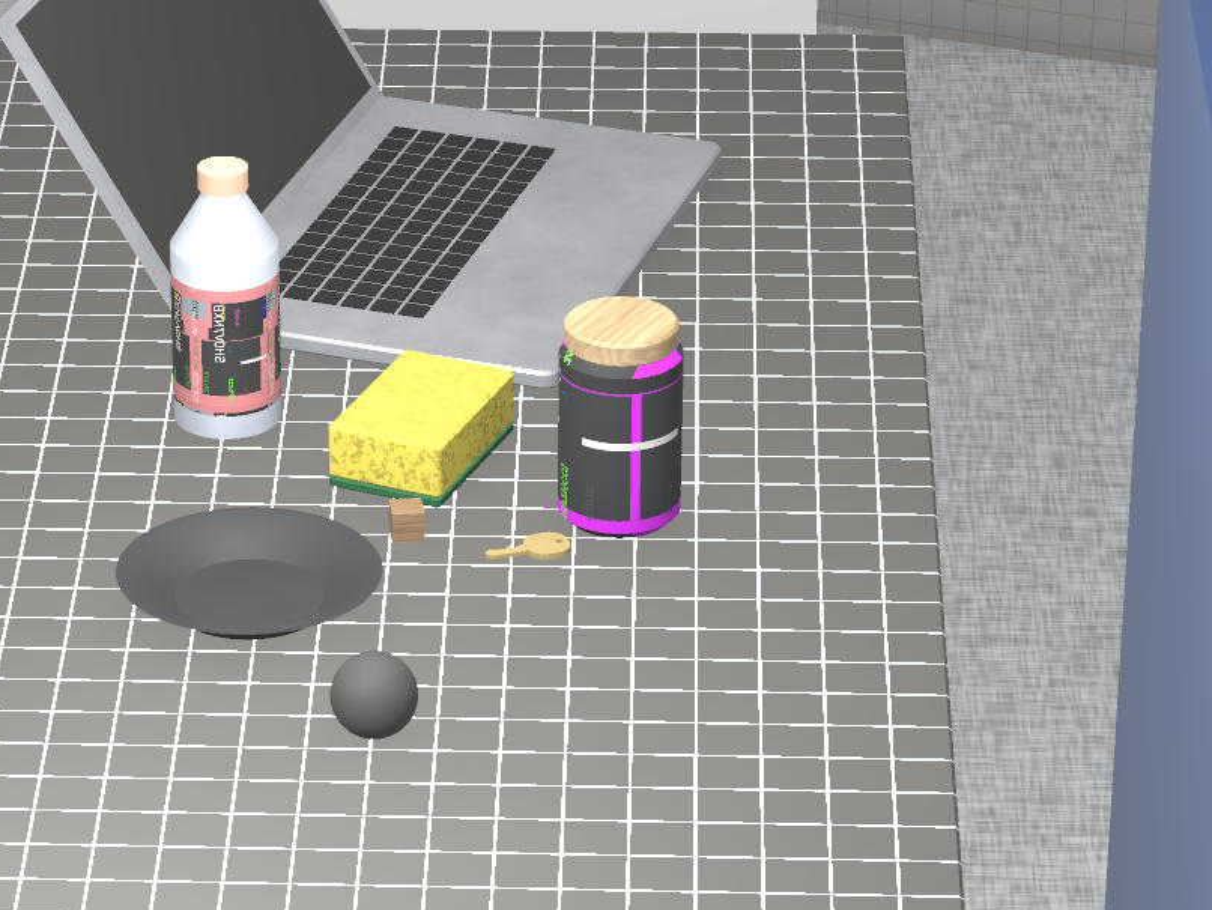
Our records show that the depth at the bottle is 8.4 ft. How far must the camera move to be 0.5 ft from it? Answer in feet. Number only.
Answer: 7.9
